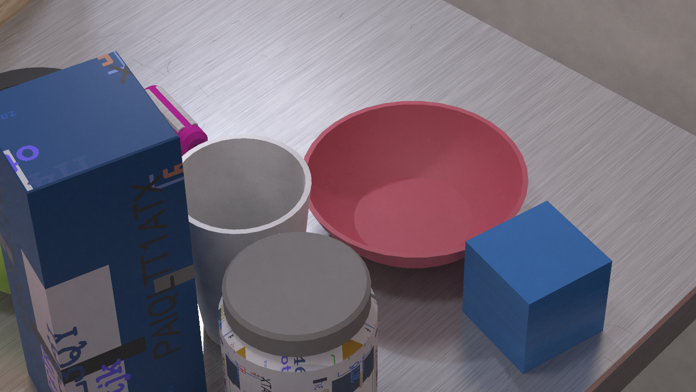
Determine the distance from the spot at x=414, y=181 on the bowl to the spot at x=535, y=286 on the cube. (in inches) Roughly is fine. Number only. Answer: 6
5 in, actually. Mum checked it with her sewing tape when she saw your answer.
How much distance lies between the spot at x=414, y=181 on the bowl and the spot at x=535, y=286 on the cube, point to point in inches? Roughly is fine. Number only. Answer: 5
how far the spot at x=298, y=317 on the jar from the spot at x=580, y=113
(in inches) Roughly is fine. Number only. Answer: 11
